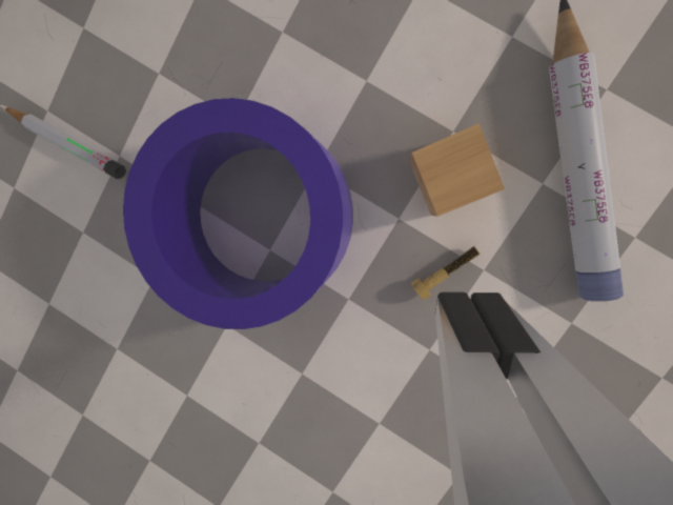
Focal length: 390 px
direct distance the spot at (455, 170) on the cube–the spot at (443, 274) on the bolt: 56 millimetres
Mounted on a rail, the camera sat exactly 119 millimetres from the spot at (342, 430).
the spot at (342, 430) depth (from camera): 119 millimetres
